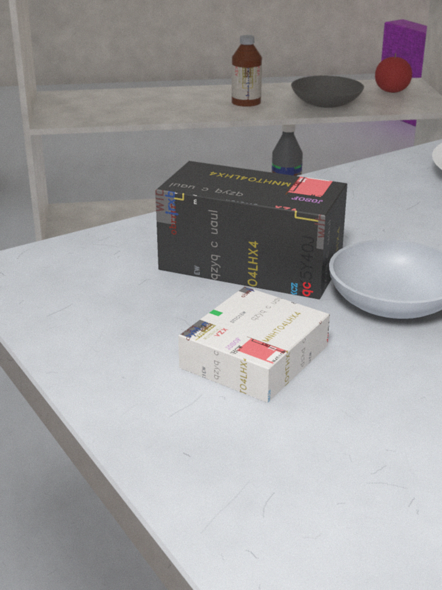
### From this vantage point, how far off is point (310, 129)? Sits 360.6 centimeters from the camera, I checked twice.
360.6 centimeters

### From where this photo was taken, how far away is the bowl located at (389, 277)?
75.2 centimeters

